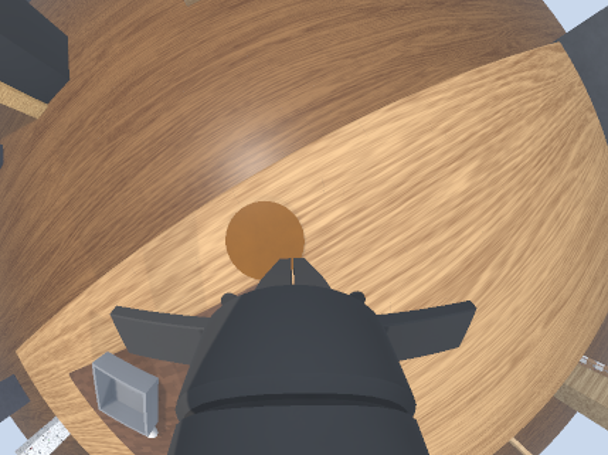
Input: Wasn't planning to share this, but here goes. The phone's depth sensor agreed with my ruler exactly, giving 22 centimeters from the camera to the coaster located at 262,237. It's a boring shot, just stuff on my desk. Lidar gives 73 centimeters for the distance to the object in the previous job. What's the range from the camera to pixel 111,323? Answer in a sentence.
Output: Along the camera's viewing axis, pixel 111,323 is 21.6 centimeters out.
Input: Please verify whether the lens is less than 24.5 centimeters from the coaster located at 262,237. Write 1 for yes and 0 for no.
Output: 1
